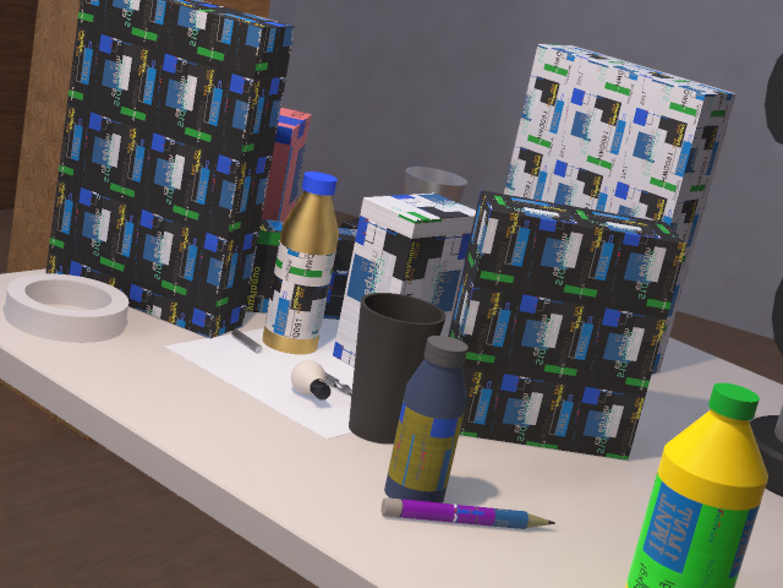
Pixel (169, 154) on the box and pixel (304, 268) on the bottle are 15.8 cm apart.
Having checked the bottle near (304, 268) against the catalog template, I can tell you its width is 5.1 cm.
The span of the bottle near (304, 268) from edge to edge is 5.1 cm.
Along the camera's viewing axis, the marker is 101.6 cm out.
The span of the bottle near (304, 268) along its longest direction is 16.8 cm.
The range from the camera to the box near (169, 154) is 125.7 cm.
